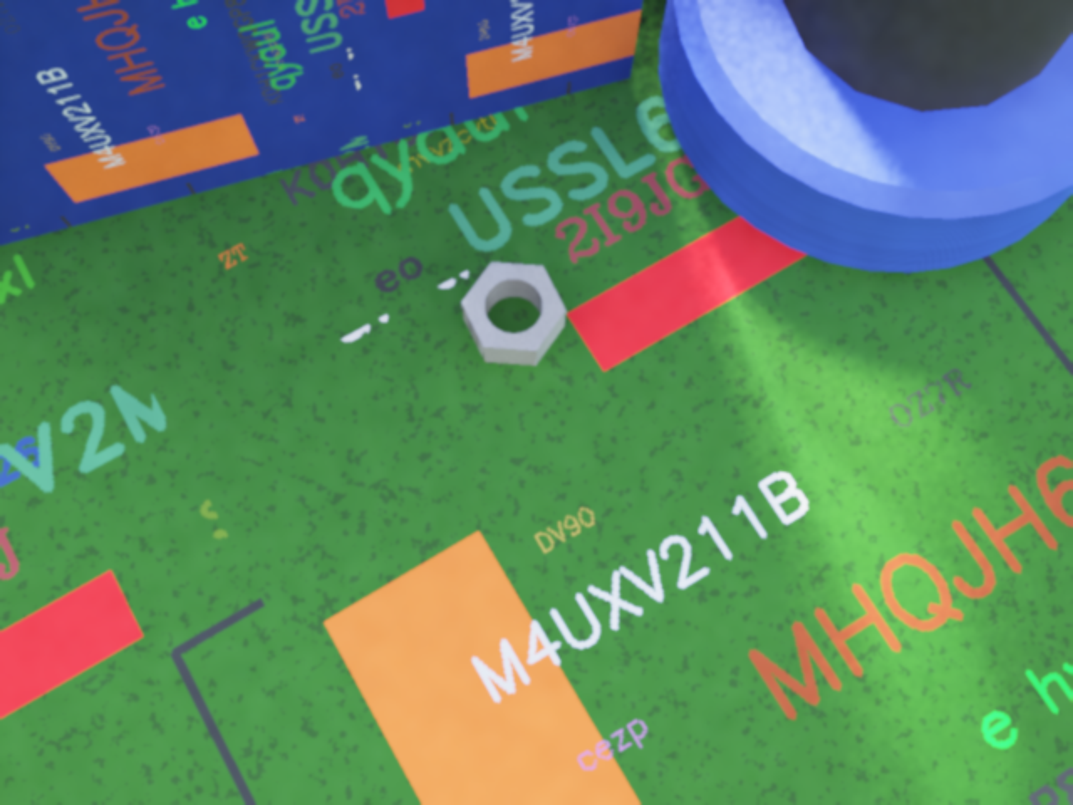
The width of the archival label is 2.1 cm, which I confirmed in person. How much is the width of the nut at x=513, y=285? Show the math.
Distance from the camera ≈ 24.1 cm
Opposite edges: (463, 310), (563, 317)
Apparent size = √((563 - 463)² + (317 - 310)²) = 100 px
Focal length ≈ 1140 px
True size = distance from the camera · apparent size / focal length = 24.1 · 100 / 1140 = 2.1 cm
